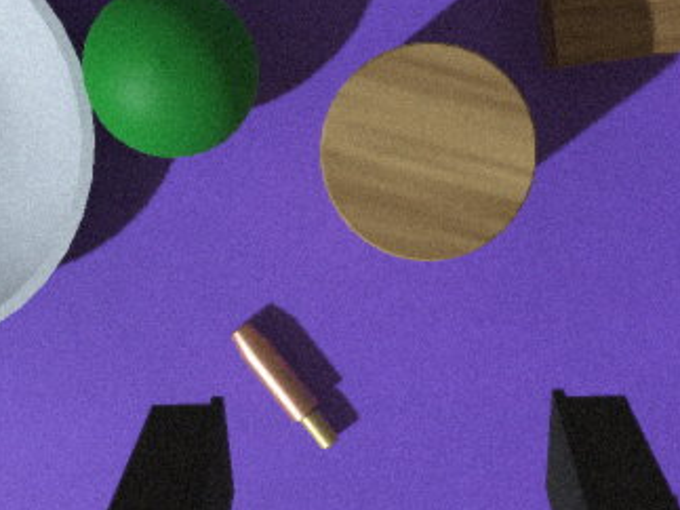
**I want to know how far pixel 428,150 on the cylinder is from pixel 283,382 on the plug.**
78 mm.

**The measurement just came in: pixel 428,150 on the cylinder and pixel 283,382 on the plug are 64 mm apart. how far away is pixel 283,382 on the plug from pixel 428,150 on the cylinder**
64 mm.

